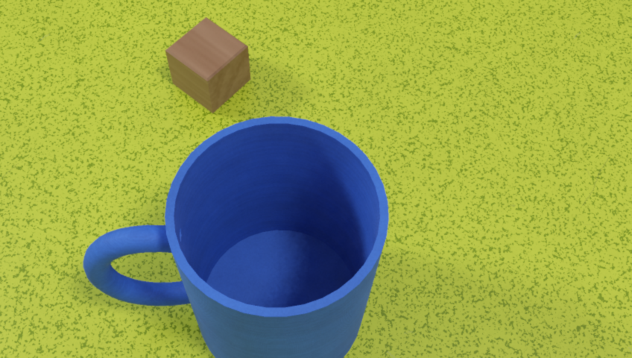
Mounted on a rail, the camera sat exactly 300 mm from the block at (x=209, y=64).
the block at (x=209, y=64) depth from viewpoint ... 300 mm
